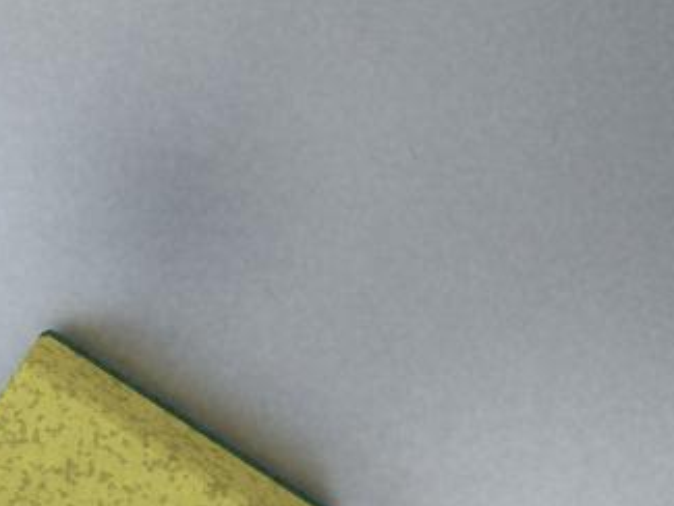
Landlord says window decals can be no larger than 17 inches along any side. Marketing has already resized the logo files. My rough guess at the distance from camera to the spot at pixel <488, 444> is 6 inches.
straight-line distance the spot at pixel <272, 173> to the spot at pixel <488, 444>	4 inches
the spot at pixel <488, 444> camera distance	11 inches
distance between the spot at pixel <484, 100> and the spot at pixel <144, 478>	6 inches
